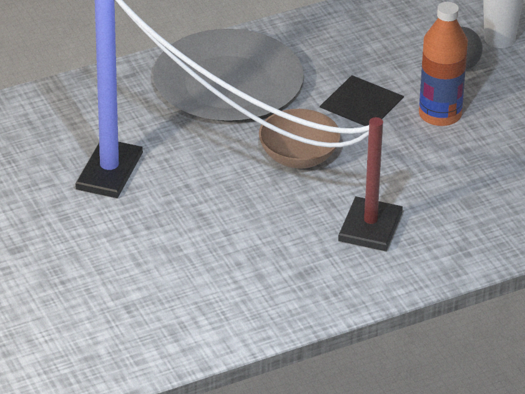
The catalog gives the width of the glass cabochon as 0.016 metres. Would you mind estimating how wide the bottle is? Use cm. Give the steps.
Distance from the camera: about 364.2 cm
Edge pixels: (422, 62), (465, 65)
Apparent span = sqrt((465 - 422)^2 + (65 - 62)^2) = 43 px
Focal length: about 2520 px
Actual span = distance from the camera * apparent span / focal length = 364.2 * 43 / 2520 = 6.2 cm
